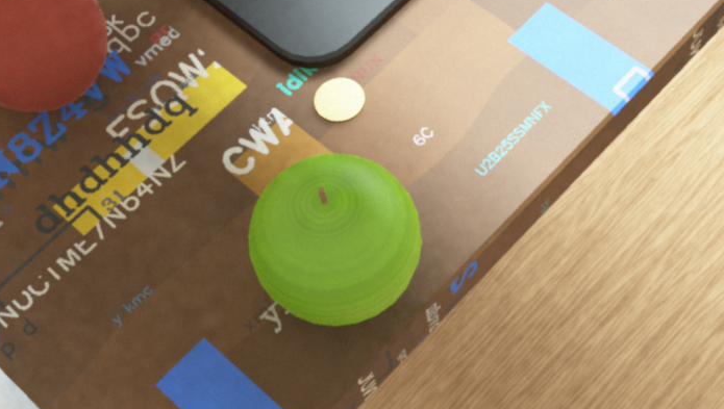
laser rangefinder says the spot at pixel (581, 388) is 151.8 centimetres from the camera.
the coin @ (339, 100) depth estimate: 62.9 centimetres
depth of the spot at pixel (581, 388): 151.8 centimetres
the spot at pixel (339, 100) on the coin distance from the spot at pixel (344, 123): 1.2 centimetres
